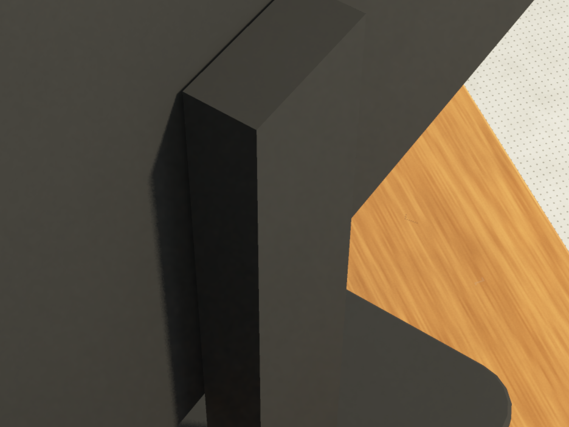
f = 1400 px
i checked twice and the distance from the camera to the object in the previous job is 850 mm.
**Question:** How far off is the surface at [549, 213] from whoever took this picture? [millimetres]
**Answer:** 1787

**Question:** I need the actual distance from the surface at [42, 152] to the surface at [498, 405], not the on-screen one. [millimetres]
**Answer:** 349

